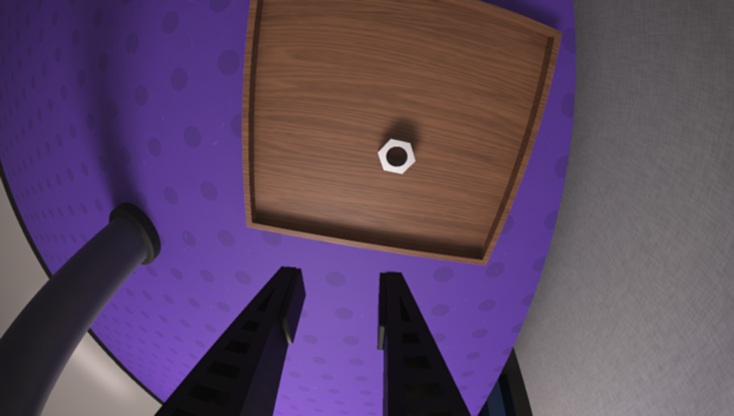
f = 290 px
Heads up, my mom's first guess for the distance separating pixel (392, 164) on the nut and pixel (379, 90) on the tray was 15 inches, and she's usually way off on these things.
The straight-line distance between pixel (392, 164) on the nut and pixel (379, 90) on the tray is 2.3 inches.
